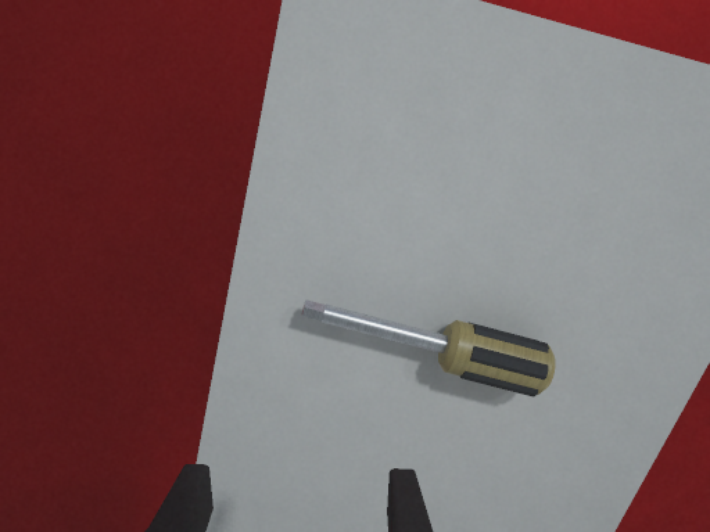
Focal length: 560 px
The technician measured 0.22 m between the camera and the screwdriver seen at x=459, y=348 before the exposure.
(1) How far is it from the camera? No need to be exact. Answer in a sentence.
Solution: The depth is 0.22 m.
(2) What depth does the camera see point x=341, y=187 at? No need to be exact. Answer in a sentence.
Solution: The depth is 0.22 m.
